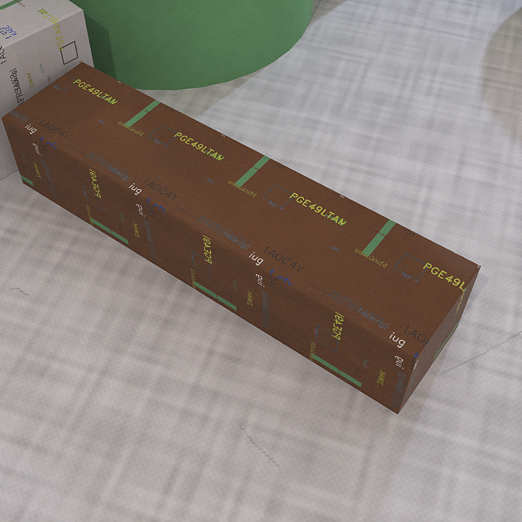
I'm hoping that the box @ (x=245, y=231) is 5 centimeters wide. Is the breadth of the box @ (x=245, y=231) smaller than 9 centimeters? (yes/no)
Yes
